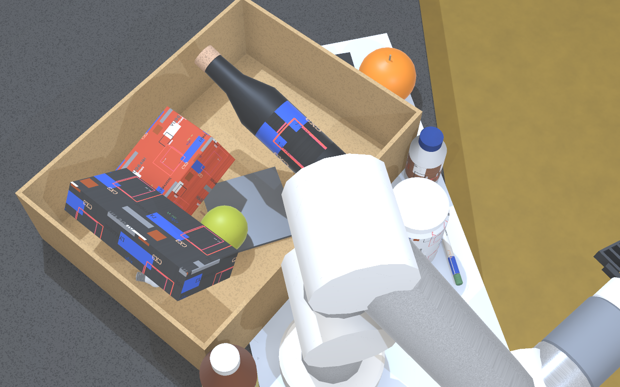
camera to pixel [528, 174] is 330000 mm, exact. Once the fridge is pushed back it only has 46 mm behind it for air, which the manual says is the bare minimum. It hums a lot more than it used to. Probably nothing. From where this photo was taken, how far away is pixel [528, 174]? I think there's been a mix-up: it looks like 2024 mm, not 330000 mm.
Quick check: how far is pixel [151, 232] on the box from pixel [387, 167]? 322 mm
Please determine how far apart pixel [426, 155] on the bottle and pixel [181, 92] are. 345 mm
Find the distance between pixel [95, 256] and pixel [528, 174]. 1332 mm
